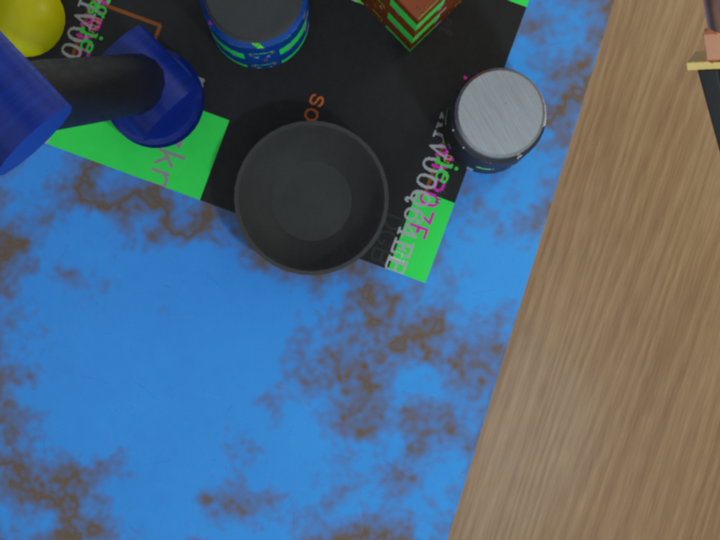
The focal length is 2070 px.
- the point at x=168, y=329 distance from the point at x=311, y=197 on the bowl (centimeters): 14.7
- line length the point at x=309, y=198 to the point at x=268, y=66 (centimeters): 10.4
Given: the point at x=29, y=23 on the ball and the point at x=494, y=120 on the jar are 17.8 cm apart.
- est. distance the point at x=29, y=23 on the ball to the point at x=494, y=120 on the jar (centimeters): 17.8
